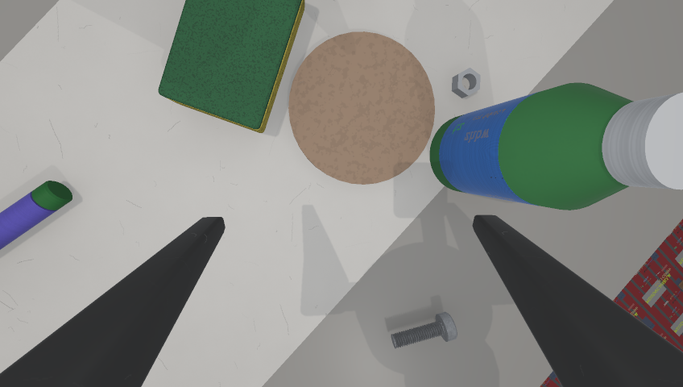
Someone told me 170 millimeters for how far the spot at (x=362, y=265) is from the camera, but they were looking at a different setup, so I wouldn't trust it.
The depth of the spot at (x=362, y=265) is 212 millimeters.
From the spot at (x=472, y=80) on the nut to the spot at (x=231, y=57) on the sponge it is 156 millimeters.
